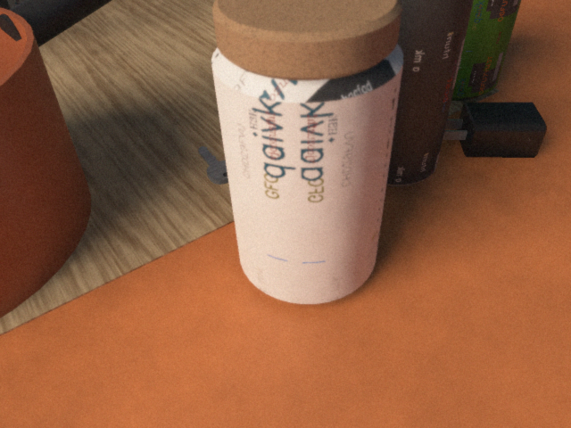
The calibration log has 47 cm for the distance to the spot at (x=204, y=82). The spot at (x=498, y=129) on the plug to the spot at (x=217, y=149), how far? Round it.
Approximately 21 cm

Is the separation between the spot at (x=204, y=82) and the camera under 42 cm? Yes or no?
No

